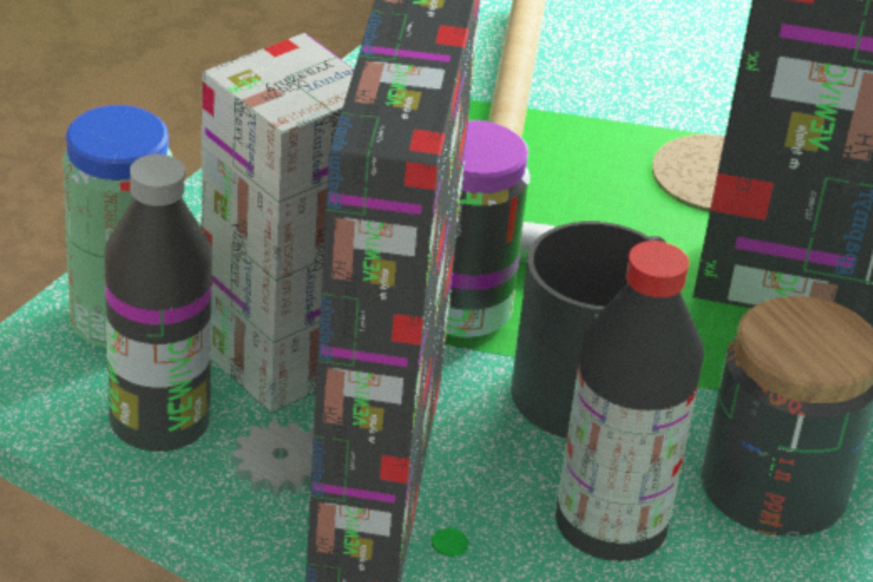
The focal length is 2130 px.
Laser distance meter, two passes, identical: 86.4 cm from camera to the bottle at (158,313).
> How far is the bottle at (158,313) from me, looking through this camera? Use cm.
86.4 cm
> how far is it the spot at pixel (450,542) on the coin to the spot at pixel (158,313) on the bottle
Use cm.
roughly 15.1 cm
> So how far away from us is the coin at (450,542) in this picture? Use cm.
roughly 86.9 cm
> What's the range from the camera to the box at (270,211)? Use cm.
roughly 86.6 cm
